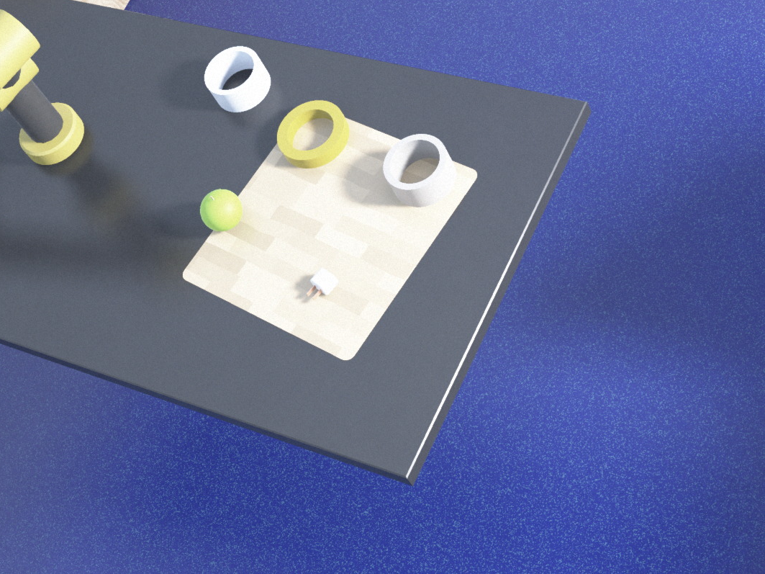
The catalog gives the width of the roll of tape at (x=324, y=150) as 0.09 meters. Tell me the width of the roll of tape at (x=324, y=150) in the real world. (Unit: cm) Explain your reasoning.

Physical span ≈ 9.0 cm (your figure)
So the width is 9.0 cm.
